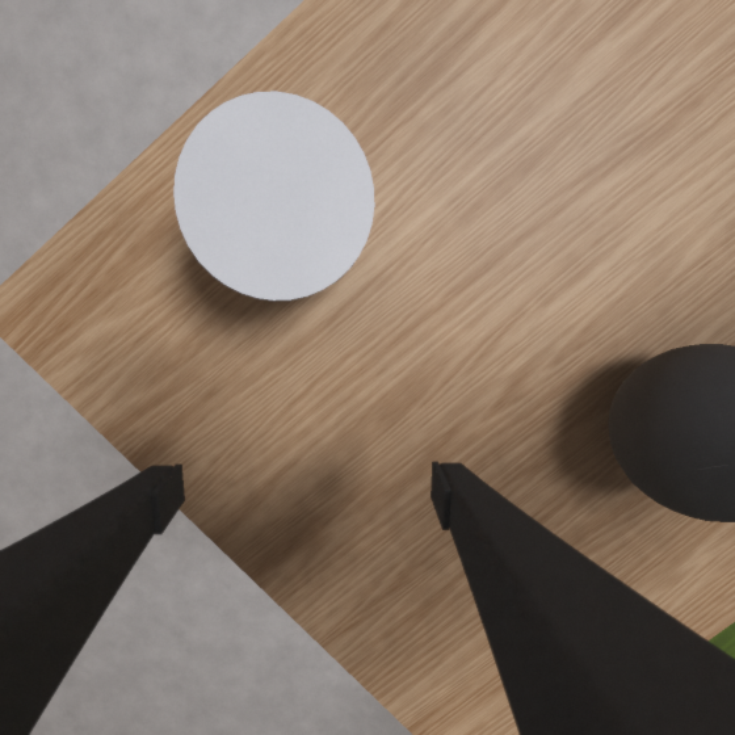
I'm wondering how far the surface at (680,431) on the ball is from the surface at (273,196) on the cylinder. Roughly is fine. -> About 15 centimeters
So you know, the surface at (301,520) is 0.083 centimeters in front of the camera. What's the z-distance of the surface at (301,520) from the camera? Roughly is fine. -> About 21 centimeters, going by the photo. Is 0.083 centimeters a typo?
